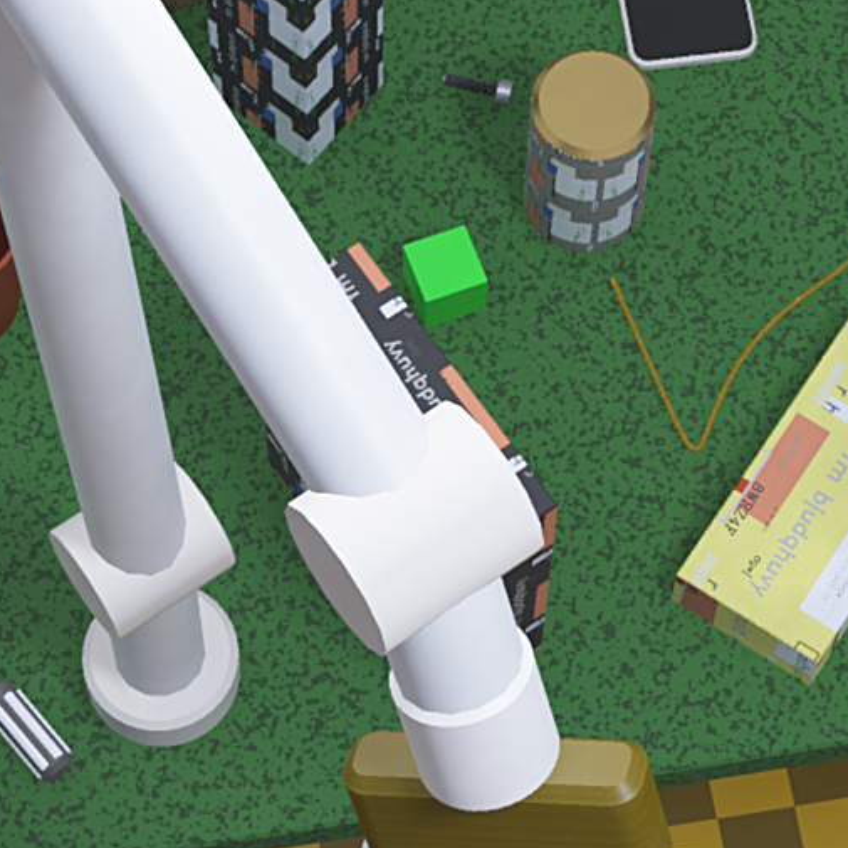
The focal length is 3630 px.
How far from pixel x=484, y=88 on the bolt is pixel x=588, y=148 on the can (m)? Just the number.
0.15

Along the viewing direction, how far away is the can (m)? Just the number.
1.89

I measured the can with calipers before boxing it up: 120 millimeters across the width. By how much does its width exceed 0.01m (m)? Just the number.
0.11

